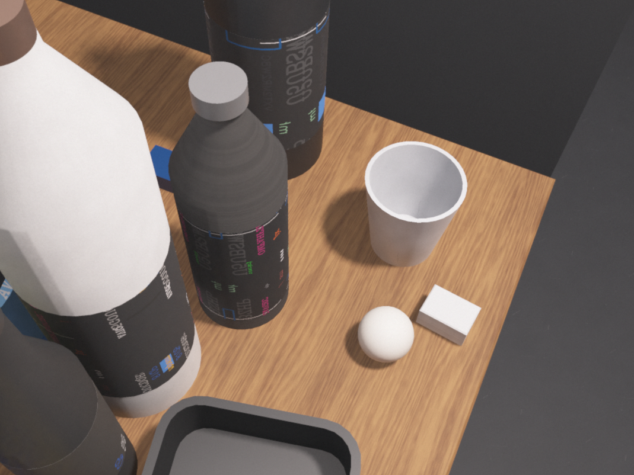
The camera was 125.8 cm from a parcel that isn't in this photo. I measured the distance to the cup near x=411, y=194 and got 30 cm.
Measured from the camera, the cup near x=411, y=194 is 30 cm away.
